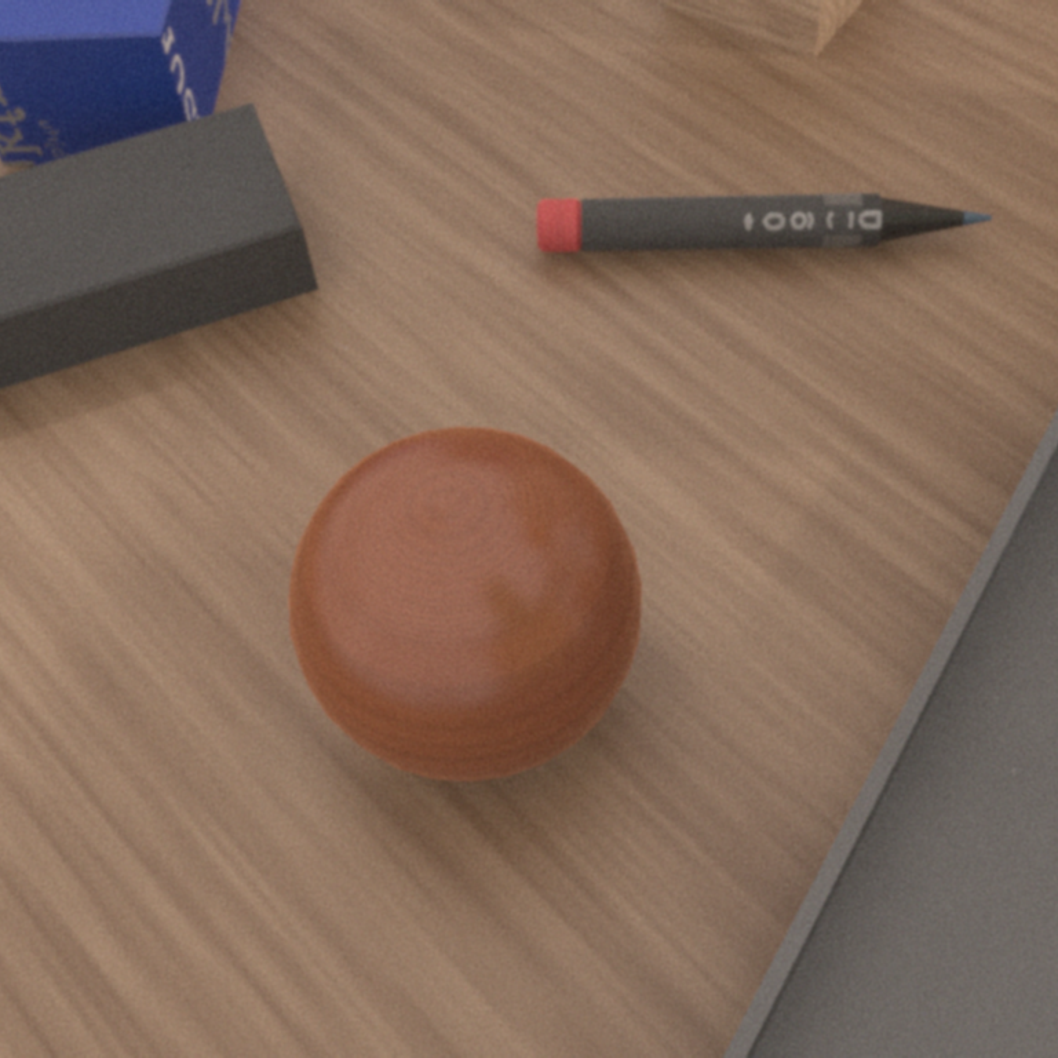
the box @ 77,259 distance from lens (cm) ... 28.8
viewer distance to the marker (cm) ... 29.4
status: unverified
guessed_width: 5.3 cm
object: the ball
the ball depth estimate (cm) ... 19.7
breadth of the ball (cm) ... 5.4
